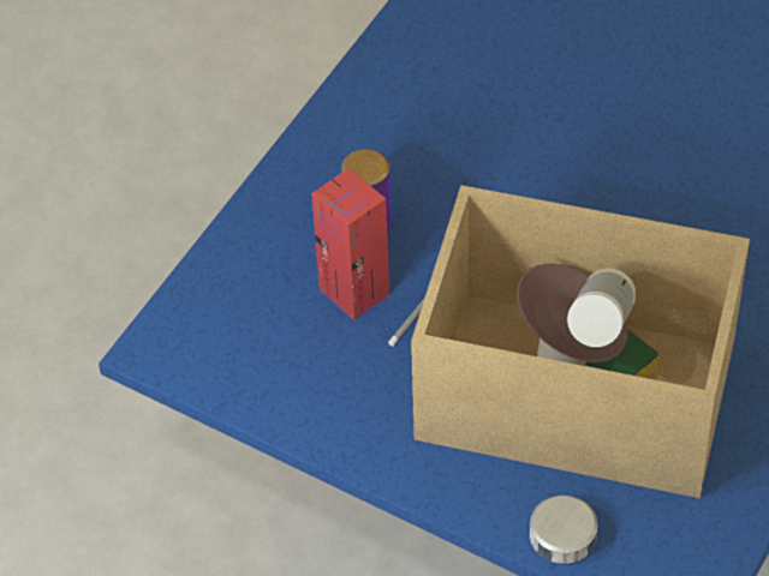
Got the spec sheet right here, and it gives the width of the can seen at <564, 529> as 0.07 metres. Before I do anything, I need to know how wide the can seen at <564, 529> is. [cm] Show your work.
Real size = 7.0 cm (from the question)
No estimate is needed, so the answer is 7.0 cm.
